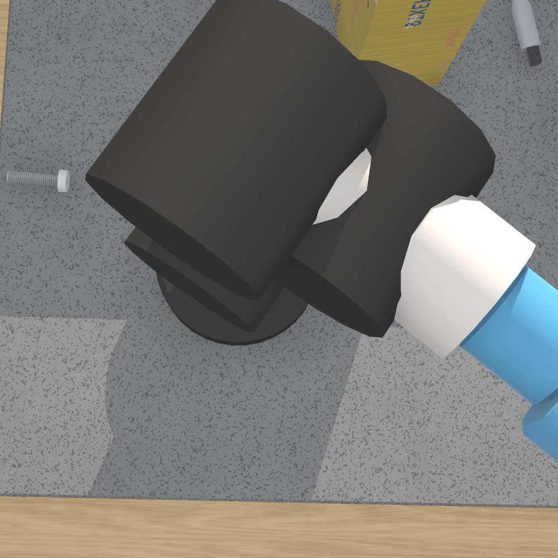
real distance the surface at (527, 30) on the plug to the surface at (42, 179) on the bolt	35 cm
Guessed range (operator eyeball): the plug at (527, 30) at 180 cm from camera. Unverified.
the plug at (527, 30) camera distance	67 cm
